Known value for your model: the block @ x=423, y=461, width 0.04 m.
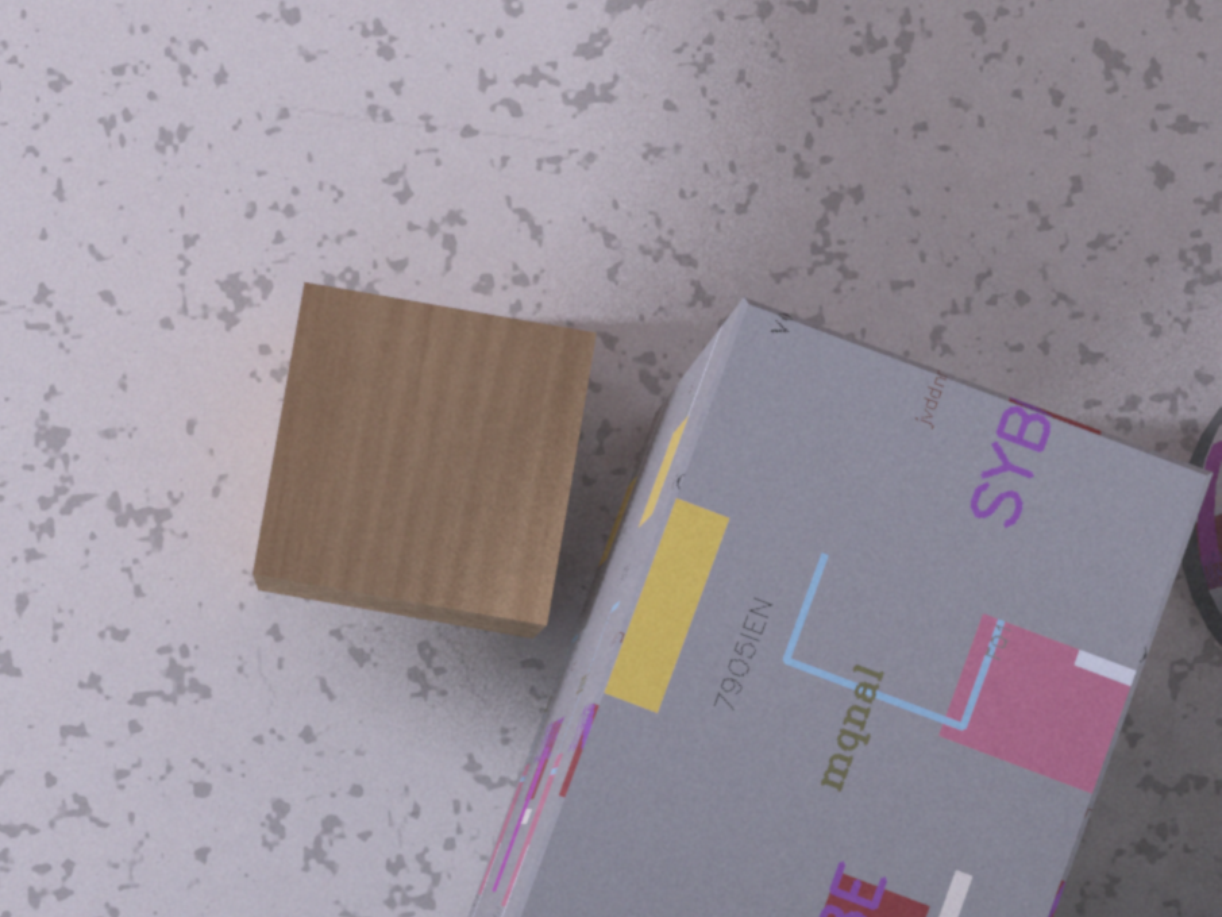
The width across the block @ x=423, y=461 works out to 0.04 m.
